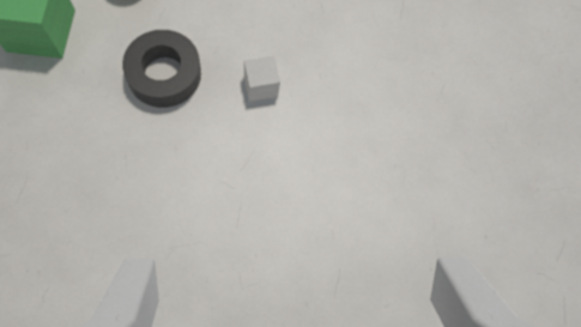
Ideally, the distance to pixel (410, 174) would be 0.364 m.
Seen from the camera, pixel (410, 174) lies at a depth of 0.405 m.
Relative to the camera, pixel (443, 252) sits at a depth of 0.386 m.
